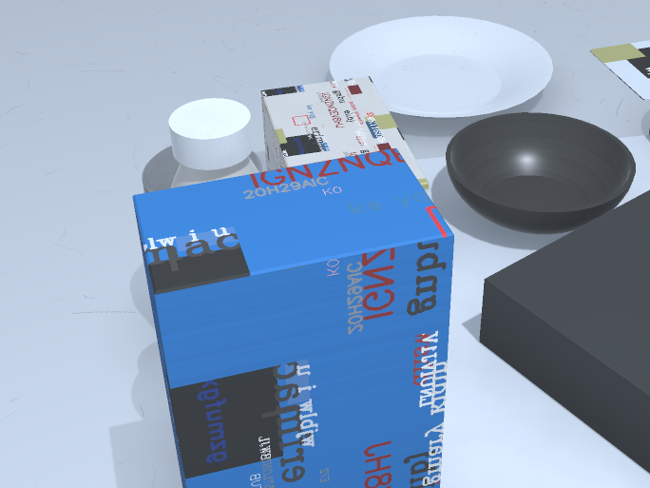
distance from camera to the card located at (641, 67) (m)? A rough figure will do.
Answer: 0.76 m
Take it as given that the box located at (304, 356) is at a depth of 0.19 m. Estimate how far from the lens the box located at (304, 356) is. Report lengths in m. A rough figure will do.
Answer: 0.19 m
